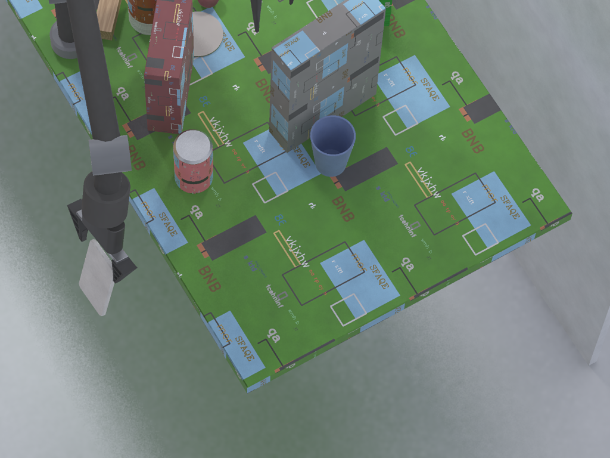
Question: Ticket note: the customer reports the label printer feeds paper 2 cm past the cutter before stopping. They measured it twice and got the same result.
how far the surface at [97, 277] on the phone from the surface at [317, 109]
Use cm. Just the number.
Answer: 52

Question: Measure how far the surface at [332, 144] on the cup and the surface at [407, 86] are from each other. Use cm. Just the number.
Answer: 18

